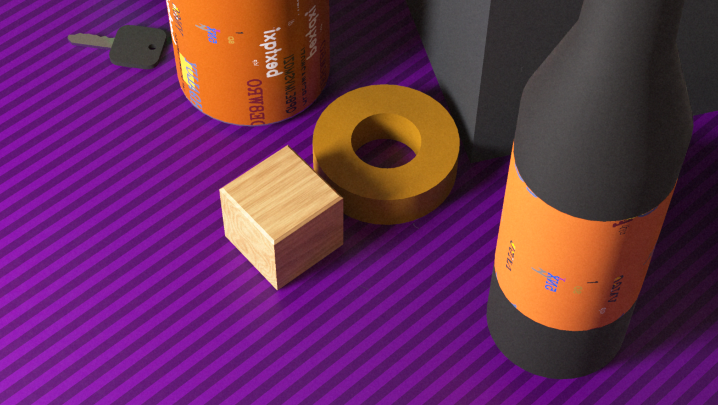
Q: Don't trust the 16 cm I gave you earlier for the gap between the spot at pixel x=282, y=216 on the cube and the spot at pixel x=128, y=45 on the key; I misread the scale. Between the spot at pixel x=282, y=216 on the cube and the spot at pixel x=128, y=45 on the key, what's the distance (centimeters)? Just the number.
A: 15.5
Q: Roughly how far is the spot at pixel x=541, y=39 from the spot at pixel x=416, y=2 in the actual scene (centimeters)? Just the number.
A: 11.4
